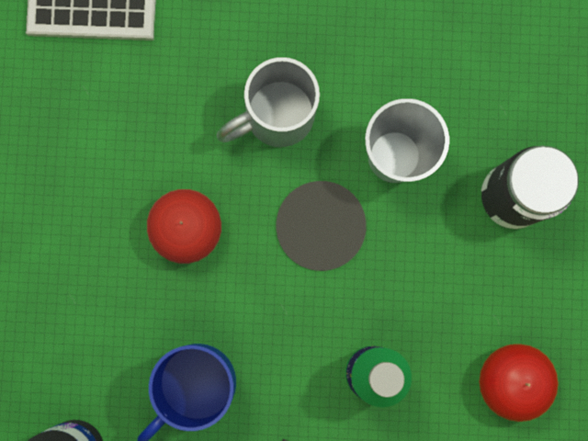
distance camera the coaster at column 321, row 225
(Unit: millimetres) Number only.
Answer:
1169
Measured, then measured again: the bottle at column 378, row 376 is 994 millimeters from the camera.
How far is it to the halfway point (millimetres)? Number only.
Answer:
497
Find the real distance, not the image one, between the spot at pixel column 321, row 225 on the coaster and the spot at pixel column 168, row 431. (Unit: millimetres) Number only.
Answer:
251
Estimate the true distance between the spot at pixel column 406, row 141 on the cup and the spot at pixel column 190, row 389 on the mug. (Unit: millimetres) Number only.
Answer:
325
